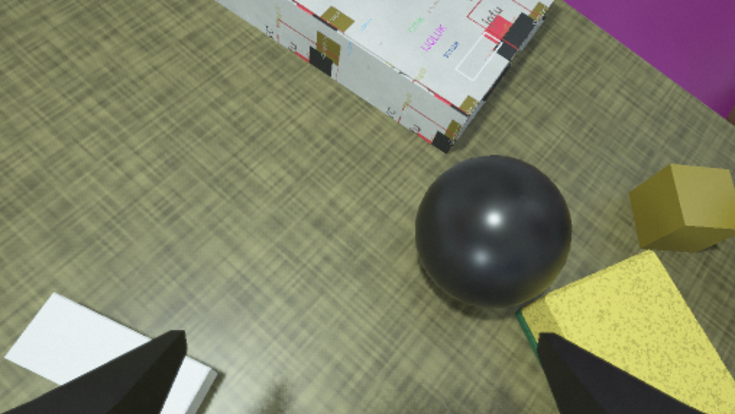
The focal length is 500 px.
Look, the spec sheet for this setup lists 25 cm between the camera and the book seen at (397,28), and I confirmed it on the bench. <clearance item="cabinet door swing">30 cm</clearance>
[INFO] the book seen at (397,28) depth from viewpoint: 25 cm.
